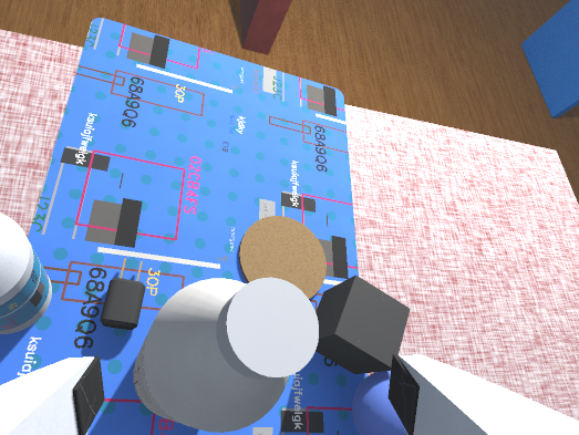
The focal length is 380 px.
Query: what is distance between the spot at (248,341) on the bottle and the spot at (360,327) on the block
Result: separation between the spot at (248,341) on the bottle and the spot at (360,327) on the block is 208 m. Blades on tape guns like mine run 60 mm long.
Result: I think there's been a mix-up: it looks like 208 mm, not 208 m.
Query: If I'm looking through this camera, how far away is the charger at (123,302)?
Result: Maybe 266 mm.
